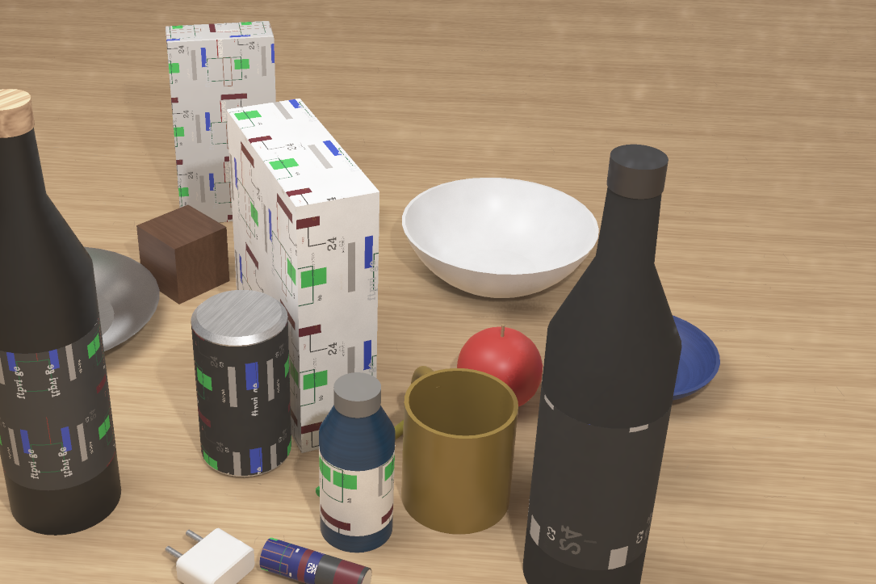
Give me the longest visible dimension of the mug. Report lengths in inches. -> 4.4
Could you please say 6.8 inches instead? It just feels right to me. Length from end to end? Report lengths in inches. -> 4.4
